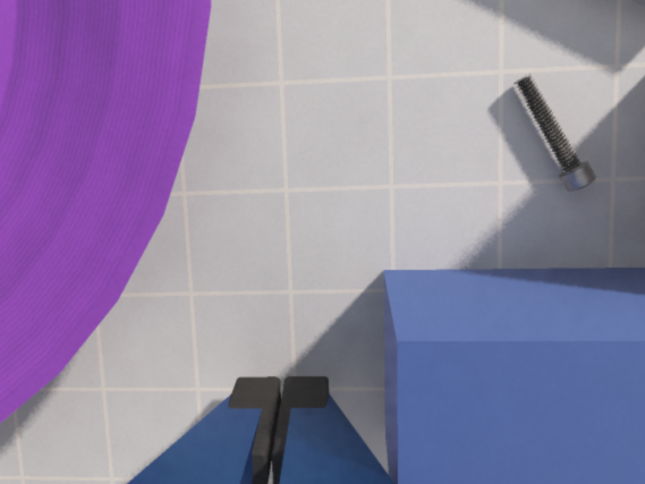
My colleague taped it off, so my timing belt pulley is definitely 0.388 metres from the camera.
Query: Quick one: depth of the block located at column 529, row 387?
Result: Around 0.081 metres
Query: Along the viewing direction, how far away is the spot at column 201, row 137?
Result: Around 0.128 metres
